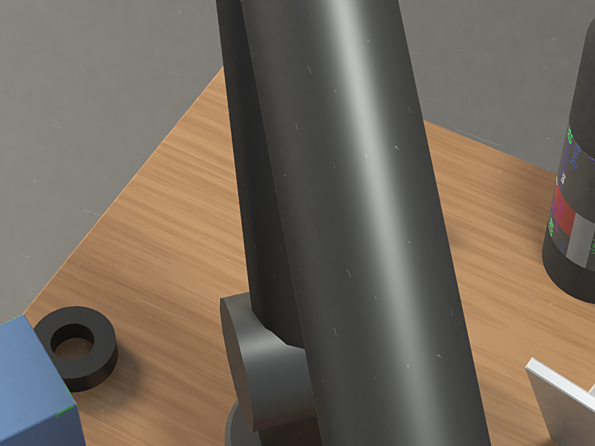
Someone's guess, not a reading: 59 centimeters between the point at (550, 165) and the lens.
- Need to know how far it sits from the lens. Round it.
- approx. 227 centimeters
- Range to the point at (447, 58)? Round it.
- approx. 240 centimeters
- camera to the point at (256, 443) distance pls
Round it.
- approx. 107 centimeters
